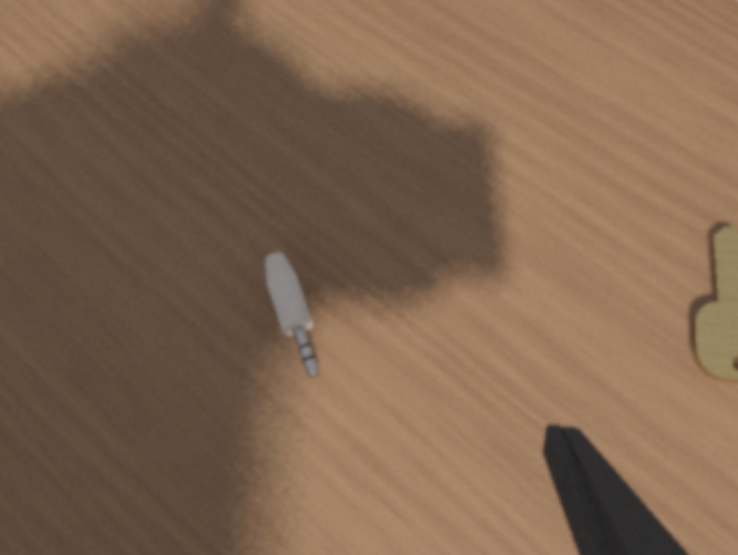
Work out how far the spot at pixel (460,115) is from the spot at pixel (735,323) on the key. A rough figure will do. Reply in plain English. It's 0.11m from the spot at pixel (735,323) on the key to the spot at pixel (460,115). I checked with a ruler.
From what you told me, 0.11m.
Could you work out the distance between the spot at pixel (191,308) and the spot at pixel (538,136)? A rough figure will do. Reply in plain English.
0.13m
